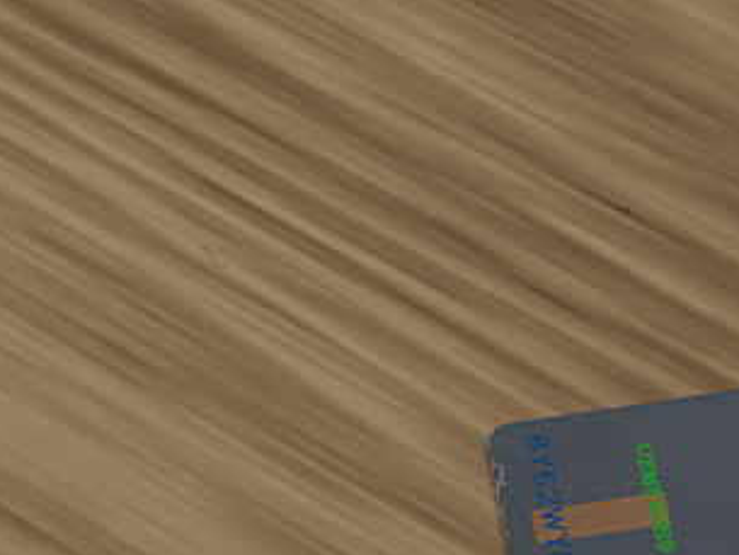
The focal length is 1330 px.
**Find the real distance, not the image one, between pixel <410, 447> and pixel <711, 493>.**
about 4.8 cm

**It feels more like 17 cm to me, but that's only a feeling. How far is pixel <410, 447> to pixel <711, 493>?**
about 4.8 cm

